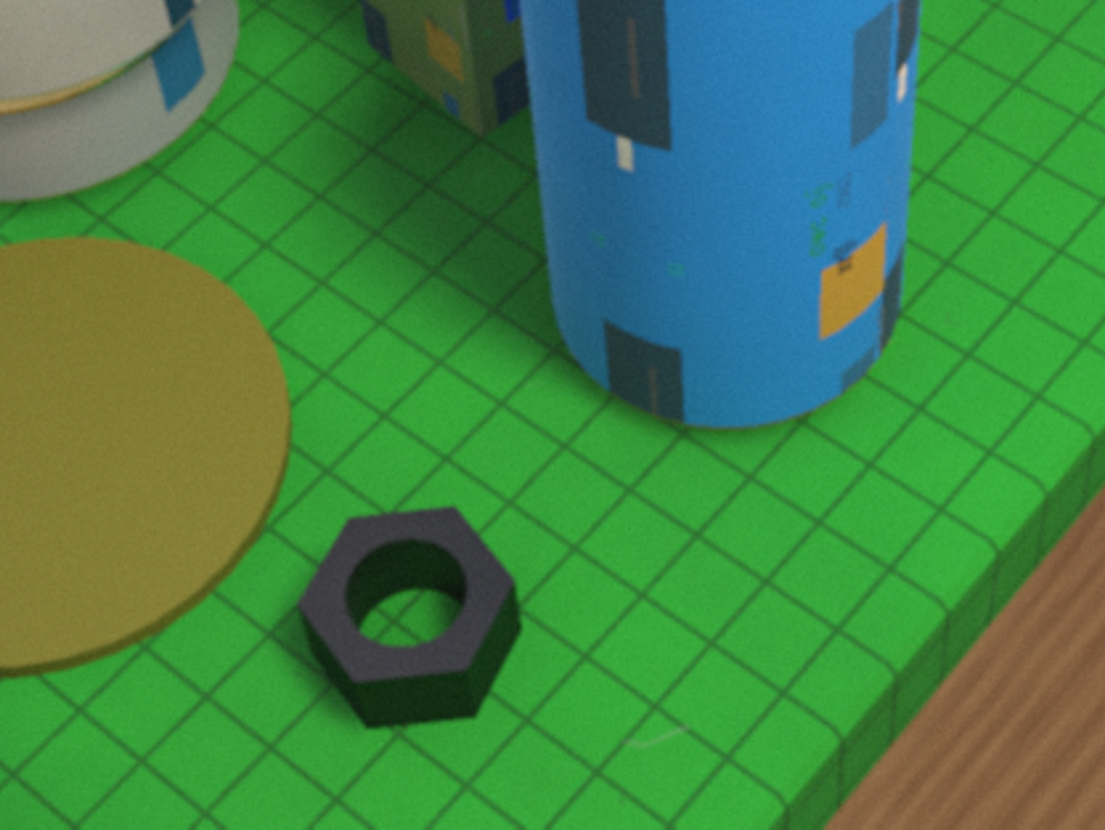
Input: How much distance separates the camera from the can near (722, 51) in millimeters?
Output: 384mm
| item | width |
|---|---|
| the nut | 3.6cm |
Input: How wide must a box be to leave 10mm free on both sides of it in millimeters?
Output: 56mm
